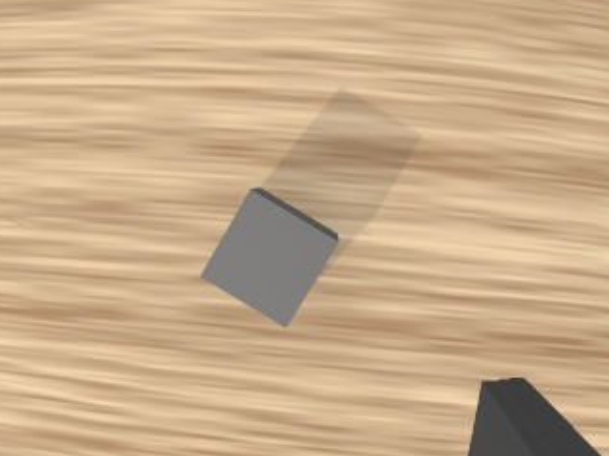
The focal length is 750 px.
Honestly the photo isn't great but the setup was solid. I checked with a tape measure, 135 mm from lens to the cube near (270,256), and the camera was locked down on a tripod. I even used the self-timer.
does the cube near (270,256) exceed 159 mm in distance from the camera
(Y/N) N.
